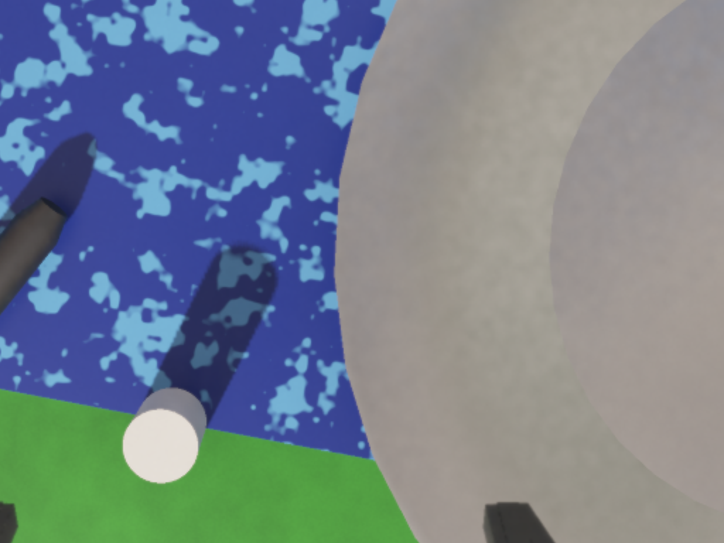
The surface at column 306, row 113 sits 9.3 inches from the camera.
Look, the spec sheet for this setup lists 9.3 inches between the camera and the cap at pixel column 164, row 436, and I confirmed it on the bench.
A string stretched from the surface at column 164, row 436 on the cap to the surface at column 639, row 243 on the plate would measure 5.3 inches.
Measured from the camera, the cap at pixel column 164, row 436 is 9.3 inches away.
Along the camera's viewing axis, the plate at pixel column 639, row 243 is 10.1 inches out.
